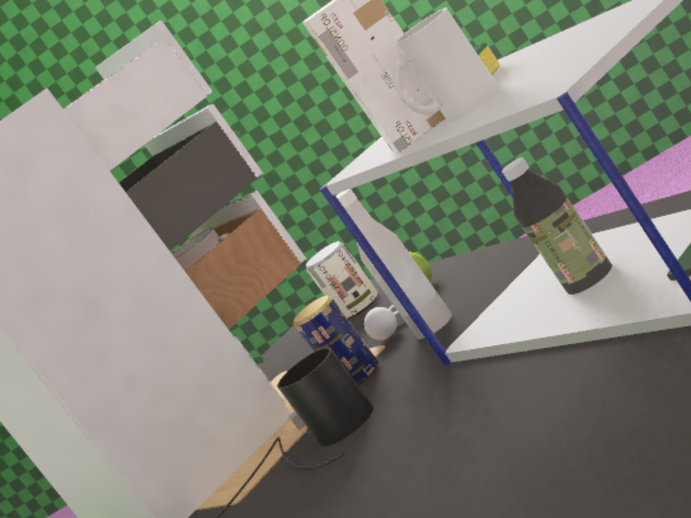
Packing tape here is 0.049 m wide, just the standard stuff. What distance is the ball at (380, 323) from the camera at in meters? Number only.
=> 2.06
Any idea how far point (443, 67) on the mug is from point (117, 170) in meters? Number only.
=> 3.73
